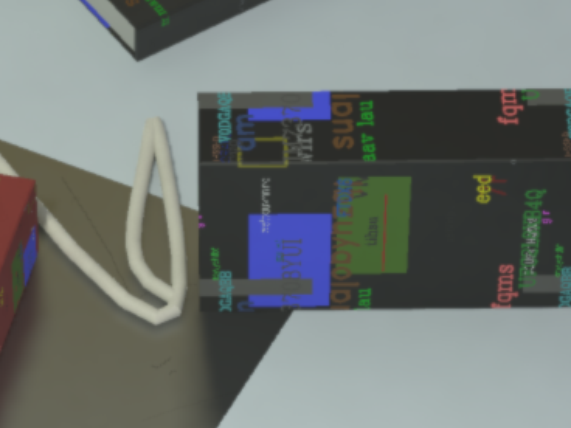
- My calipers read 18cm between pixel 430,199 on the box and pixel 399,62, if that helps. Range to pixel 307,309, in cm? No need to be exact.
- roughly 195cm
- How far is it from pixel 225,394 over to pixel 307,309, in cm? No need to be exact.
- roughly 6cm
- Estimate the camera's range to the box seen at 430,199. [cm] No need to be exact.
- roughly 190cm
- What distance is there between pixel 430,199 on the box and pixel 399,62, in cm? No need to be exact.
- 18cm
